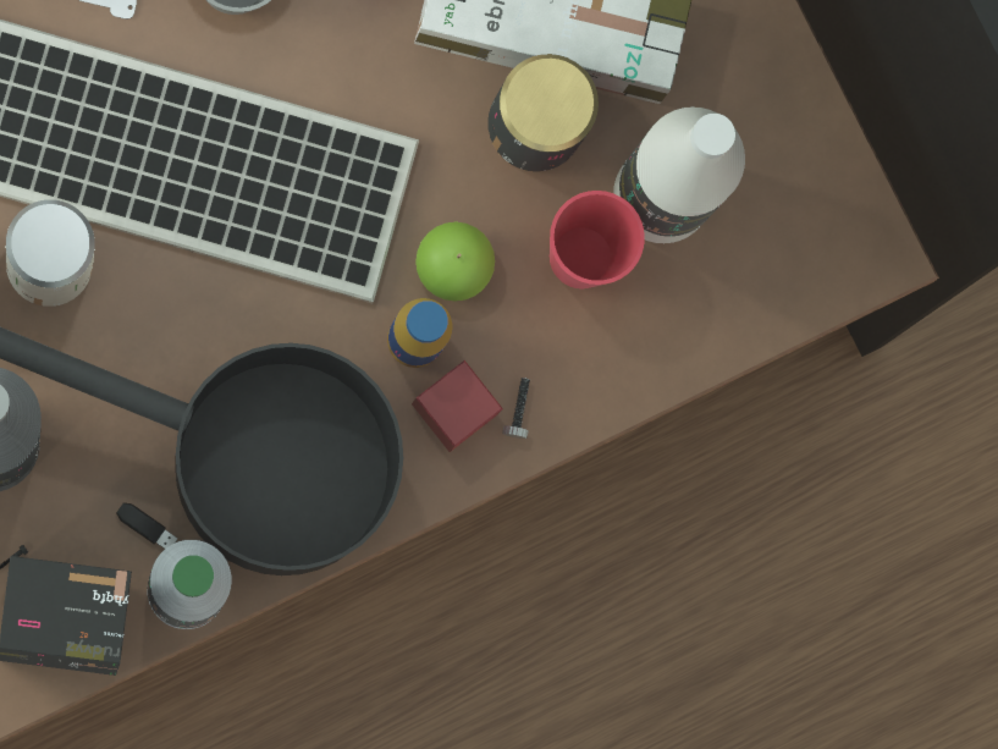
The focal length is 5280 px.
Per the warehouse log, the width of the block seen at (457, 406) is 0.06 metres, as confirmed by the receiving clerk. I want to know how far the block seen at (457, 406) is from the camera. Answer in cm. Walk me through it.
Physical span ≈ 6.0 cm, as given
Endpoints: (430, 426), (483, 385)
Span in pixels = √((483 − 430)² + (426 − 385)²) = 67 px
Depth = focal length × physical span / span in pixels = 5280 × 6.0 / 67 = 472.8 cm
